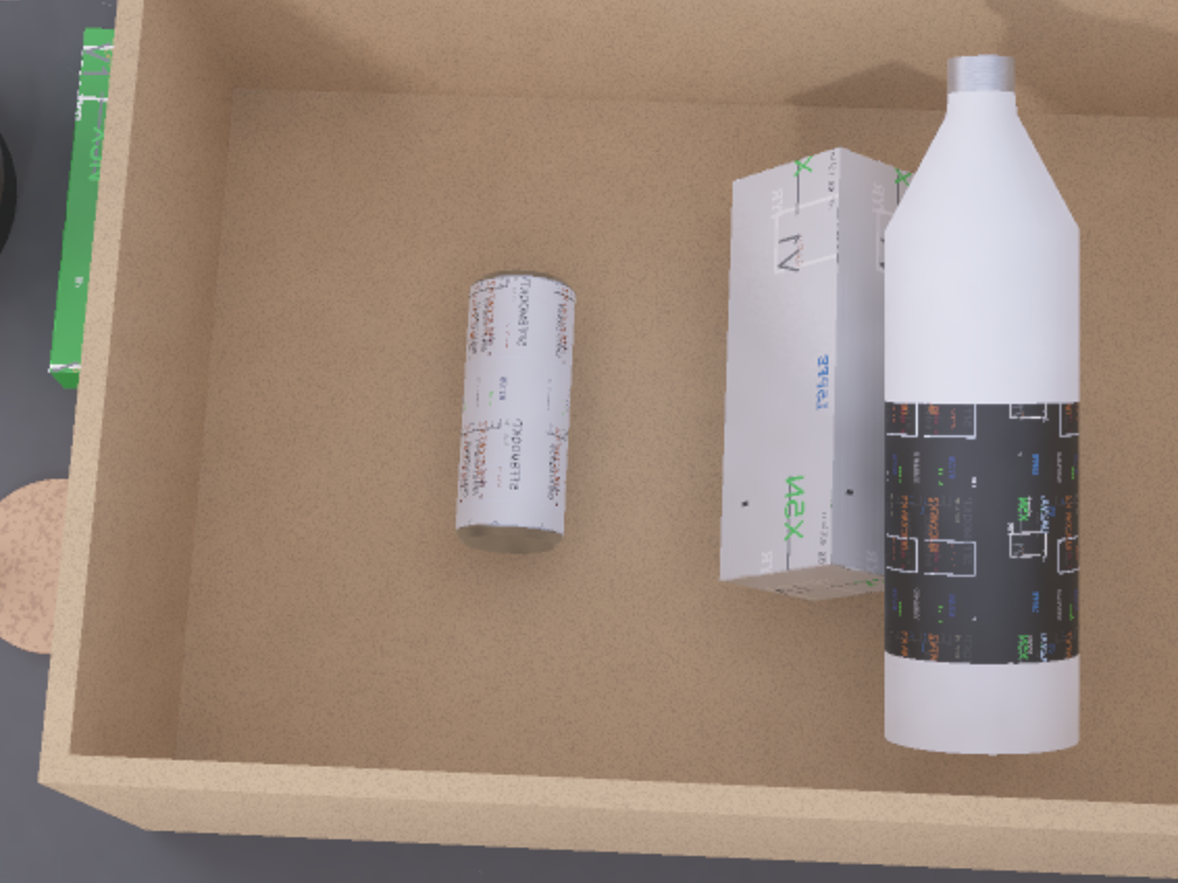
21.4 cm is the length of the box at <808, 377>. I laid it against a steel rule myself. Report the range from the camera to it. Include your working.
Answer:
Actual span = 21.4 cm (given)
Opposite edges: (793, 597), (825, 152)
Span in pixels = √((825 - 793)² + (597 - 152)²) = 446 px
Focal length ≈ 2520 px
Distance from the camera = focal length × actual span / span in pixels = 2520 × 21.4 / 446 = 120.9 cm
